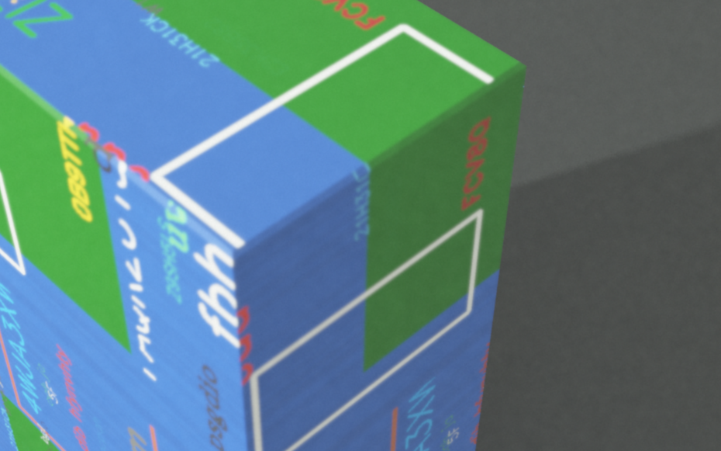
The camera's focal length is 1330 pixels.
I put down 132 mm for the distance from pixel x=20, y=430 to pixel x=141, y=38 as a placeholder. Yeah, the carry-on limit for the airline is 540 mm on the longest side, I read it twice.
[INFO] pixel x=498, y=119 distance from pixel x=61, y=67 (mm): 67
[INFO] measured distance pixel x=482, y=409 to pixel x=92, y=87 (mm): 240
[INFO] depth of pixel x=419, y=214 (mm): 205
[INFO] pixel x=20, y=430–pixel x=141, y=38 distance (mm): 129
